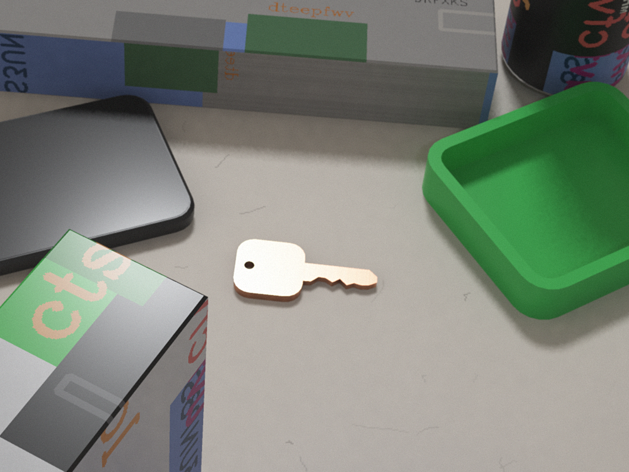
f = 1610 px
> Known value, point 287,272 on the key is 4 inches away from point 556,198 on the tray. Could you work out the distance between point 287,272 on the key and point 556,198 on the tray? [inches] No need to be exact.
4 inches
